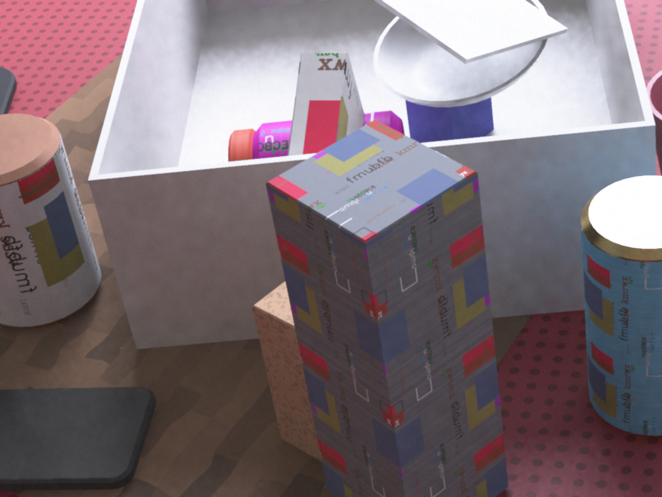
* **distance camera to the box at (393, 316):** 0.64 m
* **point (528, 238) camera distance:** 0.83 m
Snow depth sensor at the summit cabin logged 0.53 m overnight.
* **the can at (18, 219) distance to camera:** 0.86 m
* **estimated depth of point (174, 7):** 1.06 m
